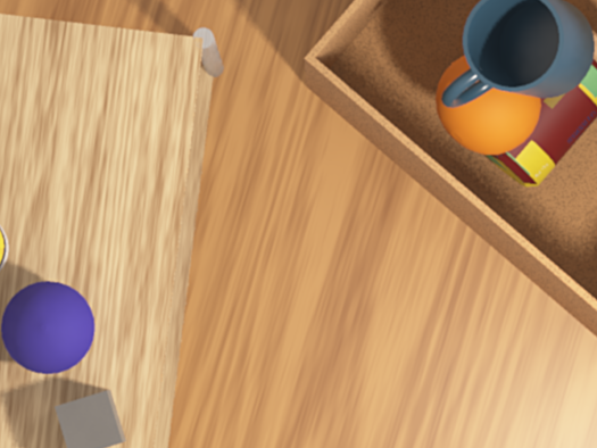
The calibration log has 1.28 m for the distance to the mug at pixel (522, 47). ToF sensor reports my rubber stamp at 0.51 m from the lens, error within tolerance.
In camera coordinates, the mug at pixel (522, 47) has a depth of 1.28 m.
